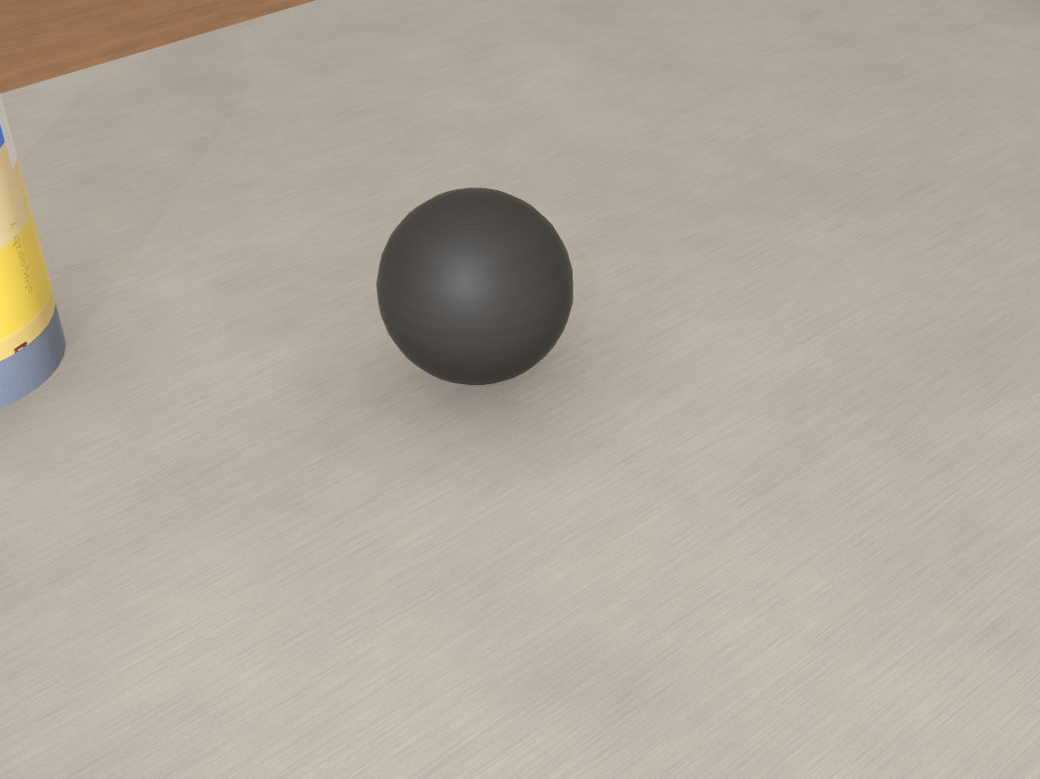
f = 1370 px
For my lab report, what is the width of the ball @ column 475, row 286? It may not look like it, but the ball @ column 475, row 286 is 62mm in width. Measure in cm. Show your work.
Physical size = 6.2 cm, as given
So the width is 6.2 cm.
